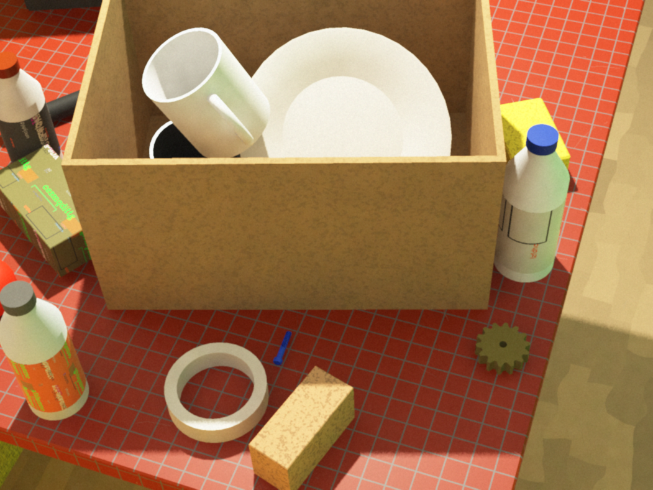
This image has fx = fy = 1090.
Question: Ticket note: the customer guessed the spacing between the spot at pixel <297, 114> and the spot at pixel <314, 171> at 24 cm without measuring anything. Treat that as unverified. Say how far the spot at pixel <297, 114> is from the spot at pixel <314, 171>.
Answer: 17.2 cm

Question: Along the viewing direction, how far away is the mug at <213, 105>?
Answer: 100 cm

